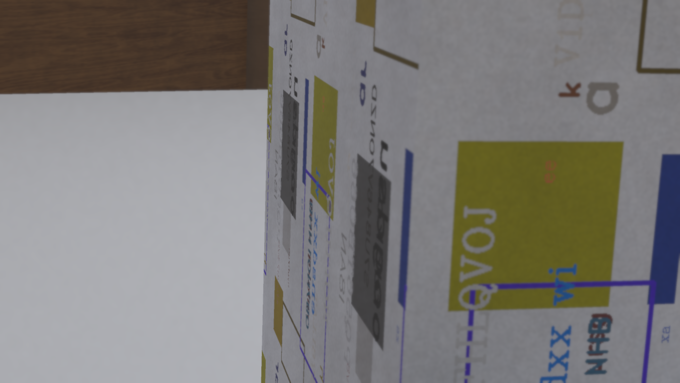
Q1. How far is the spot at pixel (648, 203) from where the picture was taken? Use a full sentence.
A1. The camera sees the spot at pixel (648, 203) at a depth of 19 centimeters.

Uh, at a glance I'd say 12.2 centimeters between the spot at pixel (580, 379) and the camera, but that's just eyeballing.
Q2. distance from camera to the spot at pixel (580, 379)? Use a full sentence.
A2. The distance from the camera to the spot at pixel (580, 379) is 19.4 centimeters.

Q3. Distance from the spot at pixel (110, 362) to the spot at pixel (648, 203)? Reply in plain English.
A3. Straight-line distance, the spot at pixel (648, 203) to the spot at pixel (110, 362): 32 centimeters.

